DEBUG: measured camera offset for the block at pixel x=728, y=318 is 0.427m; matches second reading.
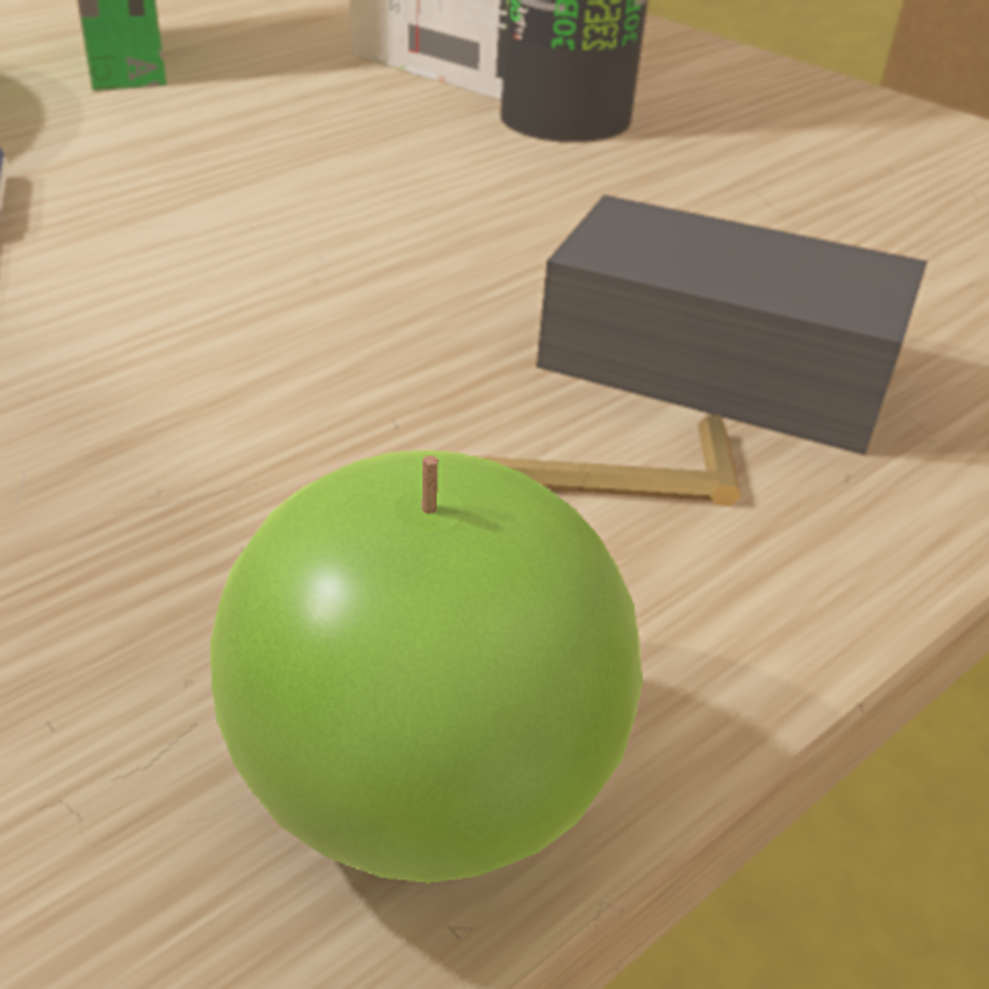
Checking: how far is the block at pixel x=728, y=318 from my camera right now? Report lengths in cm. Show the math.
Depth ~ 42.7 cm (given)
So the depth is 42.7 cm.
